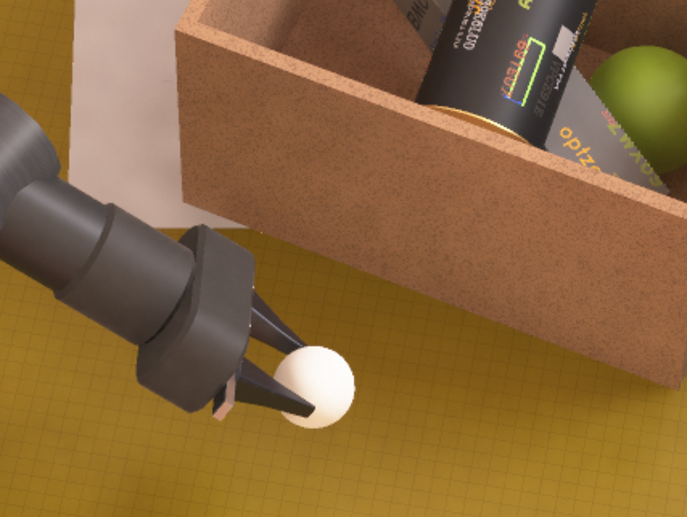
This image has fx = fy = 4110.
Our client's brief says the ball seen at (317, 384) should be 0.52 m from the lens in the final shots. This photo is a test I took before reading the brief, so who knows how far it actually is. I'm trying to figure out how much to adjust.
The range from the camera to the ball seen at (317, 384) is 2.12 m.
